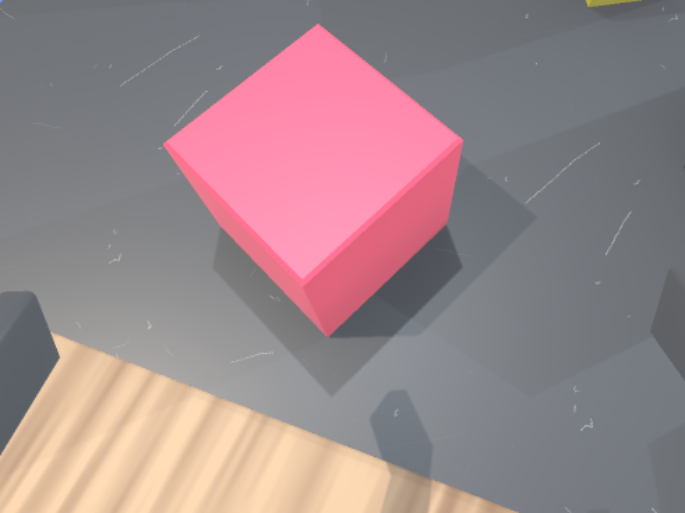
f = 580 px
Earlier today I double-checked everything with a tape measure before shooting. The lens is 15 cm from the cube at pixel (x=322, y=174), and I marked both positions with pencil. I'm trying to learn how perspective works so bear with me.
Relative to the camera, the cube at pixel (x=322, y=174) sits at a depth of 15 cm.
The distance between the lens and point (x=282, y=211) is 15 cm.
